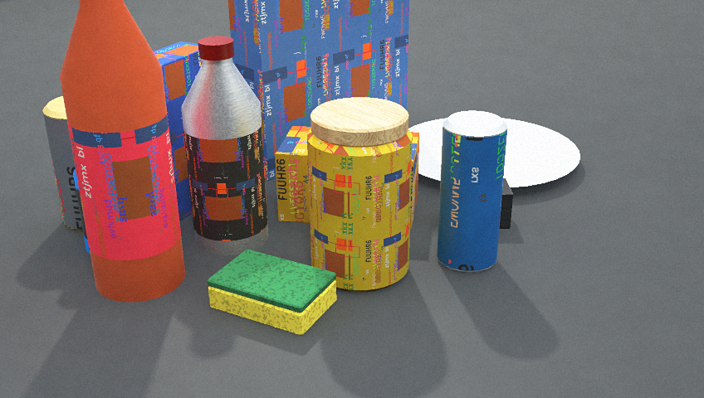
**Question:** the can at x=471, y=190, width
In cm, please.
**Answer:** About 5.1 centimetres.

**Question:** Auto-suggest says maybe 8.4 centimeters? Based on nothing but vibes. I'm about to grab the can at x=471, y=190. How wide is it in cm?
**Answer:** About 5.1 centimetres across.

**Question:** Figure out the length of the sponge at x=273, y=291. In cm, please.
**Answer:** About 9.6 centimetres, I think.

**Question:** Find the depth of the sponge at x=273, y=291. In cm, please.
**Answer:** I'd estimate 63 centimetres.

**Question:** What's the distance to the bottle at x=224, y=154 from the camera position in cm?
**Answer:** The depth is 69.2 centimetres.

